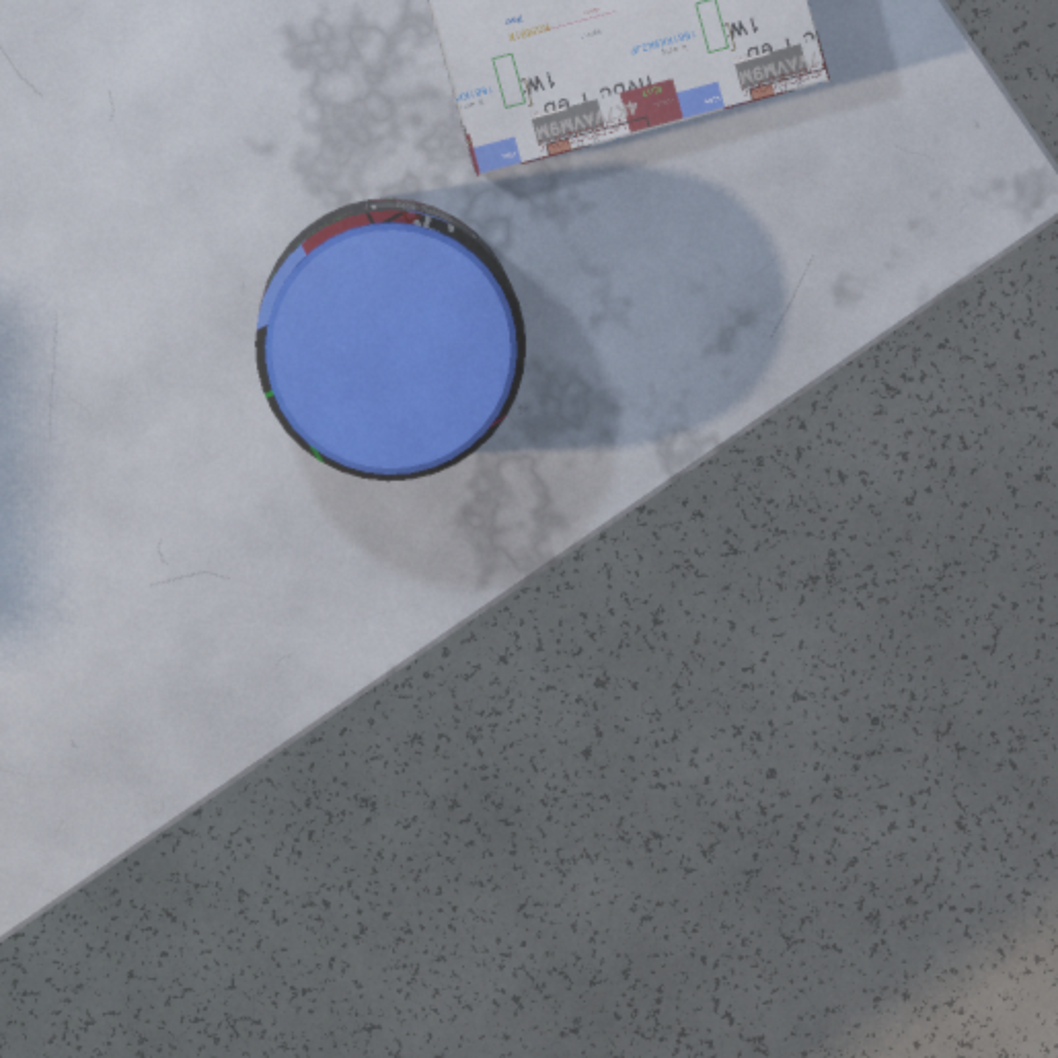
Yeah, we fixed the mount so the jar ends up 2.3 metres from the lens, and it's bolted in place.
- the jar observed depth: 2.3 metres
